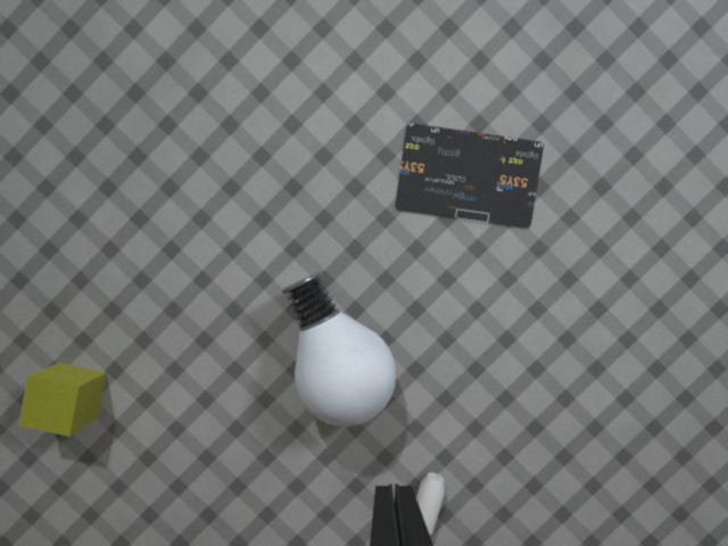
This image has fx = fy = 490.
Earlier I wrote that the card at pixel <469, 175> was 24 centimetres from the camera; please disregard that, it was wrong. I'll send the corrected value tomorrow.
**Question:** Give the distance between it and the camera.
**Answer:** 30.3 centimetres

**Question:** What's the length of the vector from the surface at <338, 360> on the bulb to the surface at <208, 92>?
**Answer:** 18.2 centimetres

